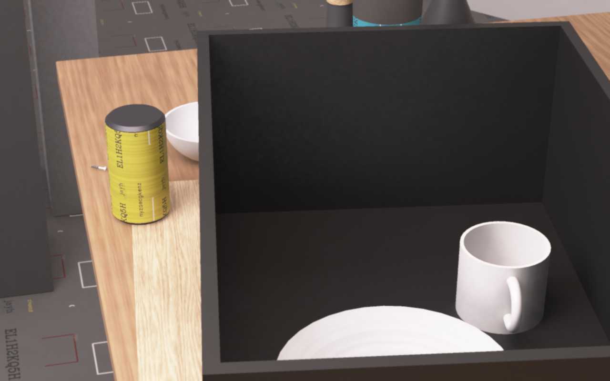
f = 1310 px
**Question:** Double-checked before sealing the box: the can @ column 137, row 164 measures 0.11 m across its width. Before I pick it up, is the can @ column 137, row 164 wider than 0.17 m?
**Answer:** No.

